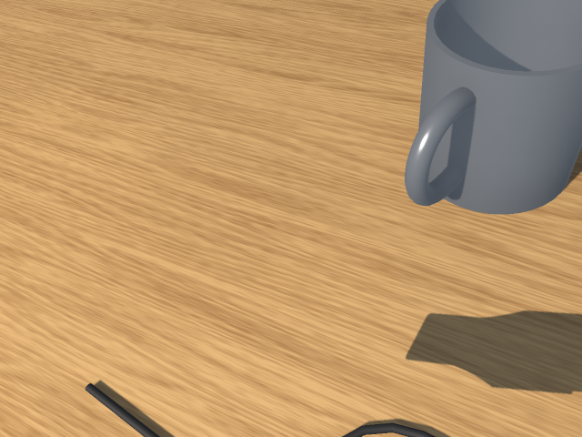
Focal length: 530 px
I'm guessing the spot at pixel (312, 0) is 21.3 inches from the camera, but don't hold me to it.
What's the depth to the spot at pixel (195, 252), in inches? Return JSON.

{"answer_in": 10.6}

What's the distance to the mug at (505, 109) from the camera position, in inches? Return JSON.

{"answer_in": 8.4}

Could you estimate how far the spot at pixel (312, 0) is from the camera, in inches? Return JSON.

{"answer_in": 16.6}

